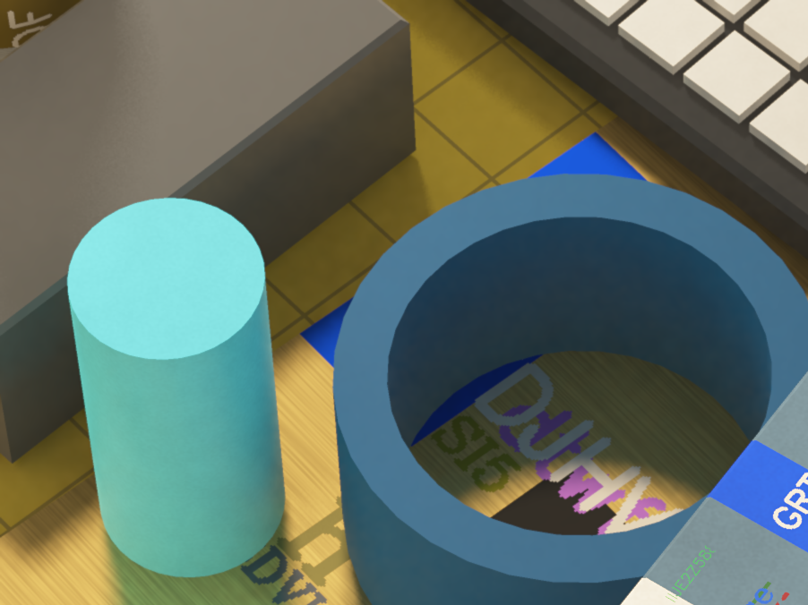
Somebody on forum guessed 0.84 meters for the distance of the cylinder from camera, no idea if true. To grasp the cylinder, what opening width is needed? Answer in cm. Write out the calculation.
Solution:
Depth ≈ 103.6 cm
Opposite edges: (83, 396), (273, 378)
Apparent size = √((273 − 83)² + (396 − 378)²) = 191 px
Focal length ≈ 5290 px
True size = depth × apparent size / focal length = 103.6 × 191 / 5290 = 3.7 cm
